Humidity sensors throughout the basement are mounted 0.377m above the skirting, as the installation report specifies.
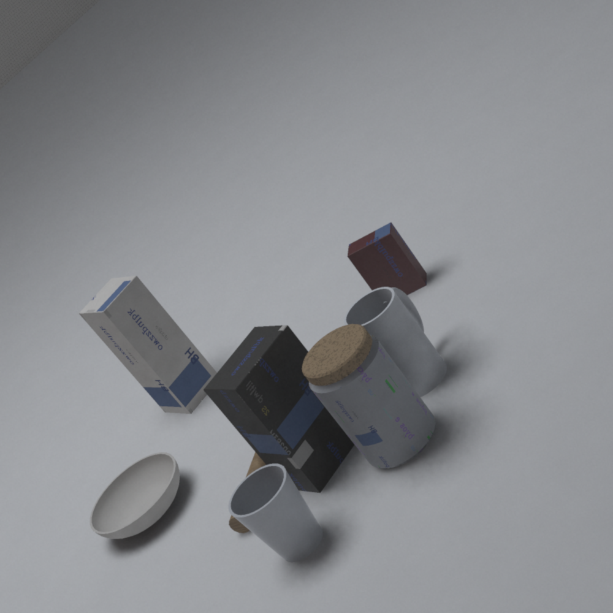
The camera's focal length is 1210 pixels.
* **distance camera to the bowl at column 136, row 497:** 1.535m
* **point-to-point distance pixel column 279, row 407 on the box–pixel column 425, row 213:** 0.519m
